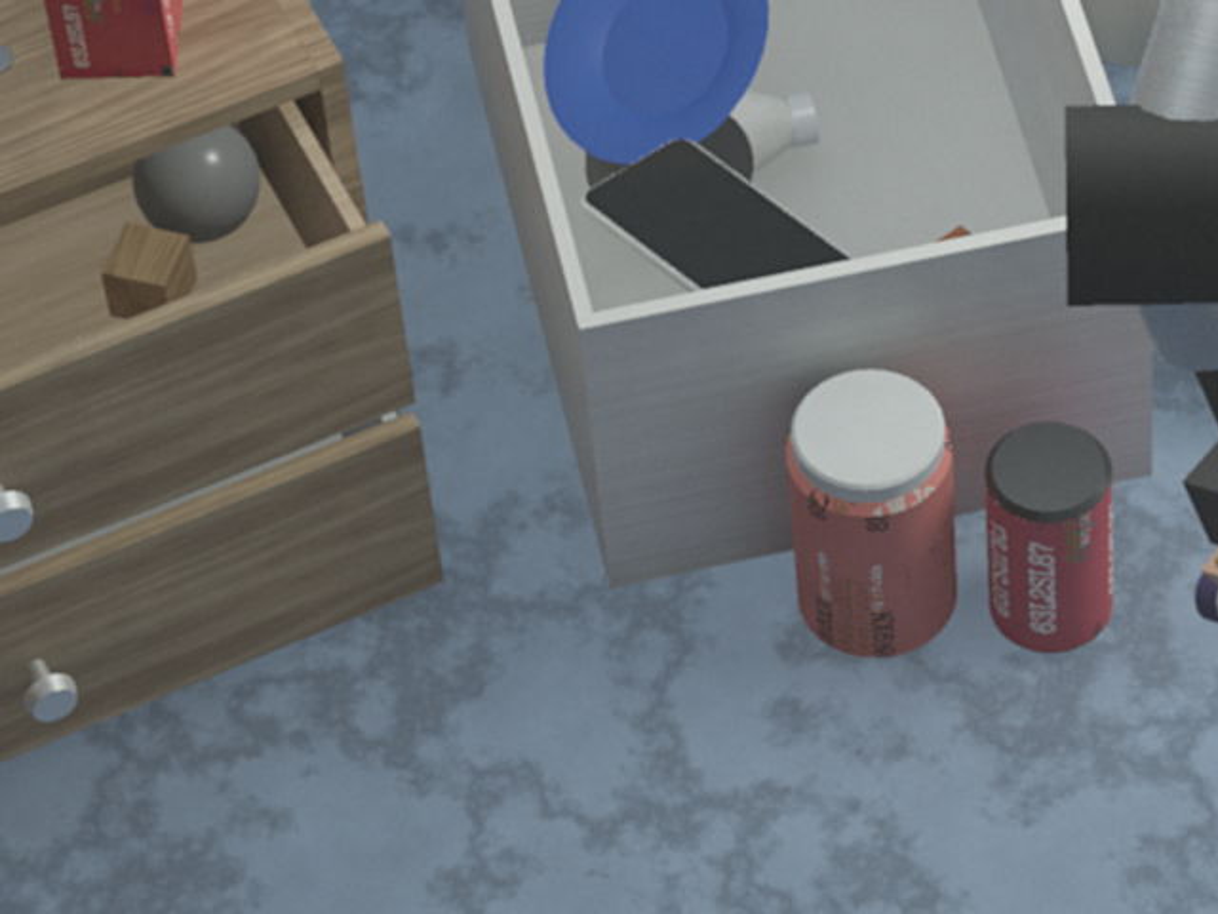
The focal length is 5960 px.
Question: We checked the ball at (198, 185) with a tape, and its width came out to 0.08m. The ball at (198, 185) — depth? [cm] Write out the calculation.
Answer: Real size = 8.0 cm (as stated)
Edge pixels: (142, 213), (258, 168)
Apparent size = sqrt((258 - 142)**2 + (213 - 168)**2) = 124 px
Depth = focal length * real size / apparent size = 5960 * 8.0 / 124 = 384.5 cm
